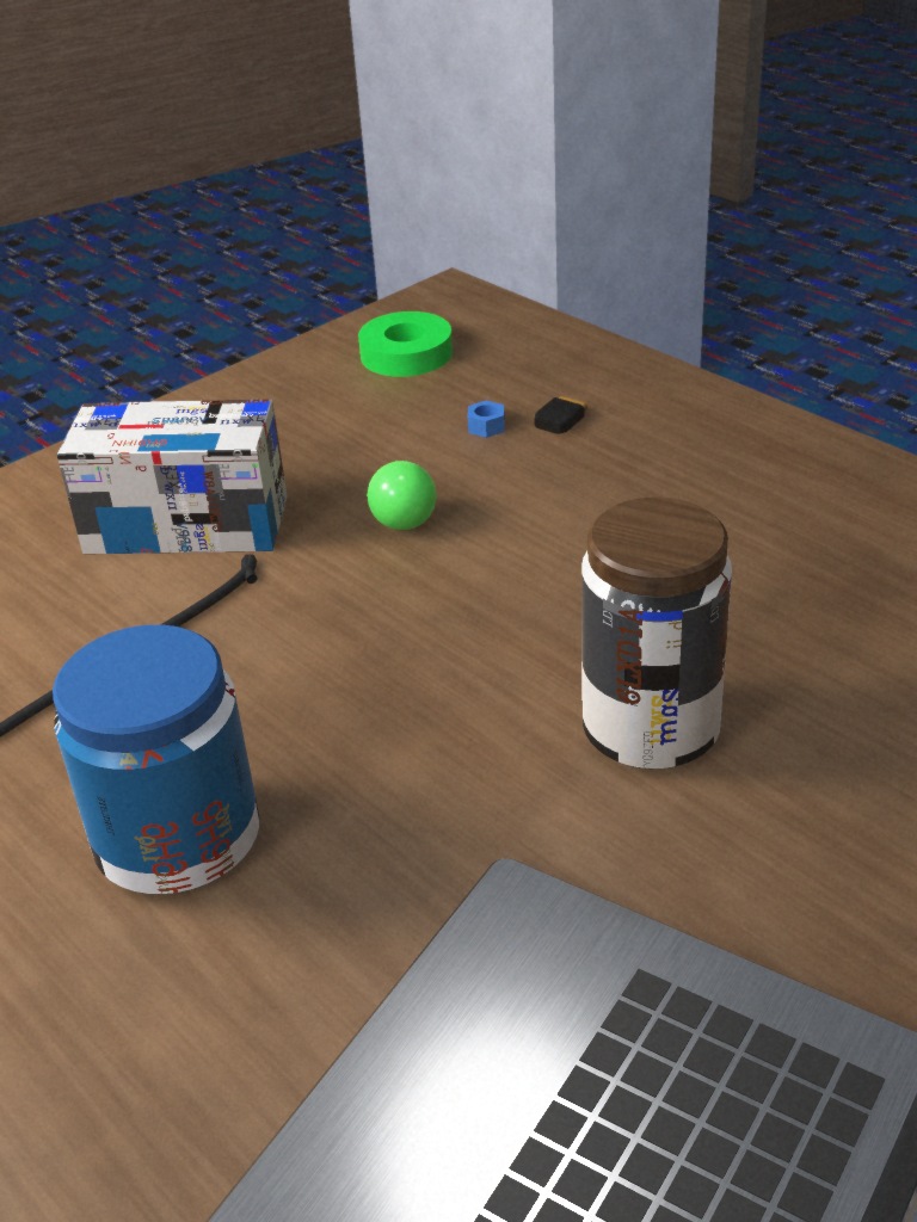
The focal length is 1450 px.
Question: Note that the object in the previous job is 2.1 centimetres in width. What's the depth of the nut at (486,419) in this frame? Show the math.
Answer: Real size ≈ 2.5 cm
Endpoints: (468, 419), (504, 419)
Size in pixels = 504 - 468 = 36 px
Distance from the camera = focal length × real size / size in pixels = 1450 × 2.5 / 36 = 100.7 cm
